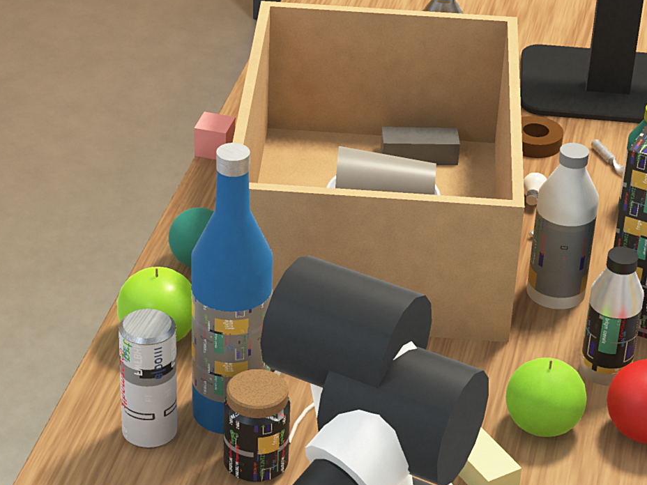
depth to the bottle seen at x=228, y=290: 1.72 metres
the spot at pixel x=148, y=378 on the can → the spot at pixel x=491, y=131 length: 0.69 metres
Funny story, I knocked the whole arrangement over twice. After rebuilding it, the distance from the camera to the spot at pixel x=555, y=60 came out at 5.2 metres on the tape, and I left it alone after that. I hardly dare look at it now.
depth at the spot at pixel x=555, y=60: 5.2 metres
